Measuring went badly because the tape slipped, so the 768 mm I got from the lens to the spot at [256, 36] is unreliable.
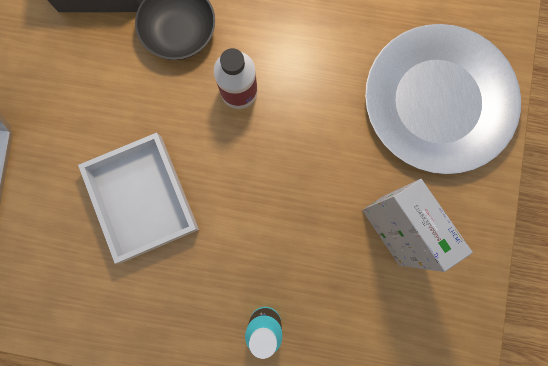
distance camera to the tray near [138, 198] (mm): 639
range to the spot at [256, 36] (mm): 677
